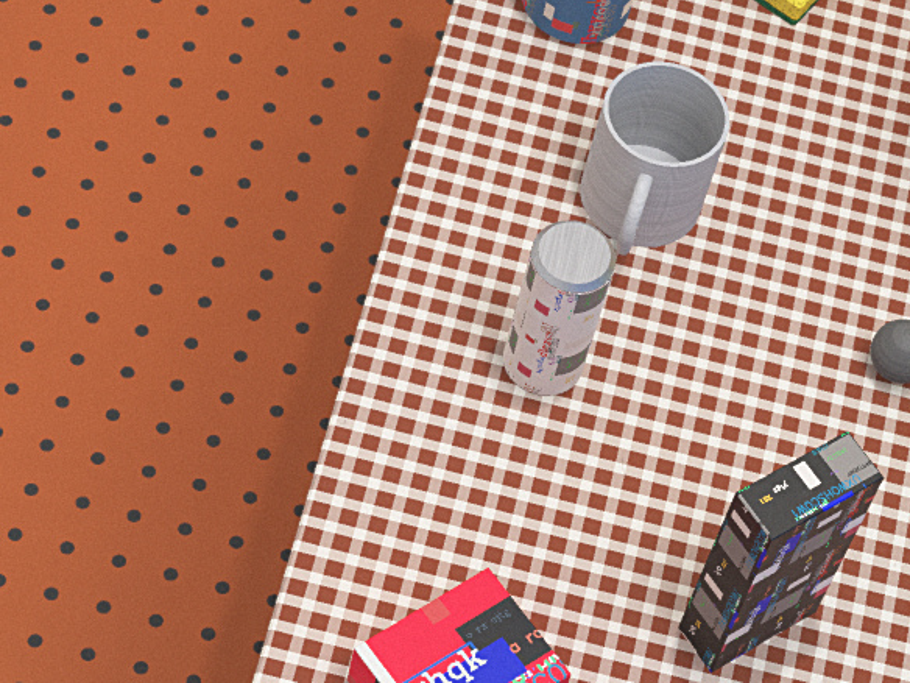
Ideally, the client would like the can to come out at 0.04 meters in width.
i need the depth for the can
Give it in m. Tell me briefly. Its depth is about 1.85 meters.
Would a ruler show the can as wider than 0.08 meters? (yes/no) no
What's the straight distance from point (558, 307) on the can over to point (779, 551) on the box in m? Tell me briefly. About 0.22 meters, straight-line.
